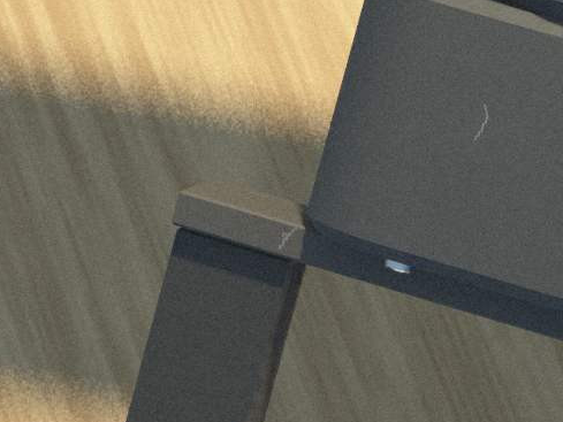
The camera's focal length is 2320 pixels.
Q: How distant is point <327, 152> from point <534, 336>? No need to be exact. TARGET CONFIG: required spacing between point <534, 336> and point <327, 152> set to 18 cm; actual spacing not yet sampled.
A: 15 cm
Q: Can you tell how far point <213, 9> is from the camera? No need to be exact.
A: 54 cm
